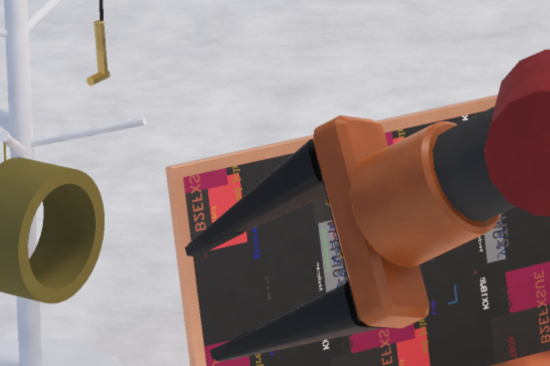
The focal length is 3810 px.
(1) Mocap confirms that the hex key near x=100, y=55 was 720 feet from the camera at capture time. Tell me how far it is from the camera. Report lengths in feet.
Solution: 720 feet can't be right. It looks like about 9.5 feet.
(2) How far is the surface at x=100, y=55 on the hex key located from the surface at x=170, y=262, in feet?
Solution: approximately 1 foot
